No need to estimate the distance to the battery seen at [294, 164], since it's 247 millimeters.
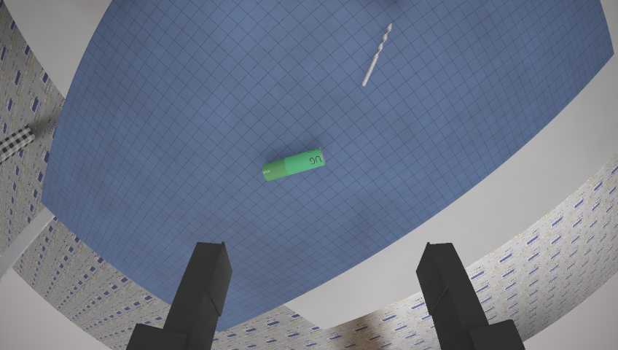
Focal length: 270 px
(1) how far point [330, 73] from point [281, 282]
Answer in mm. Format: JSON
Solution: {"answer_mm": 278}
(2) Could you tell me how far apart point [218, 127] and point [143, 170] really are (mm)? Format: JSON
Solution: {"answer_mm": 111}
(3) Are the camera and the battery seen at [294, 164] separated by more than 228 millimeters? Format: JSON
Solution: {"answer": true}
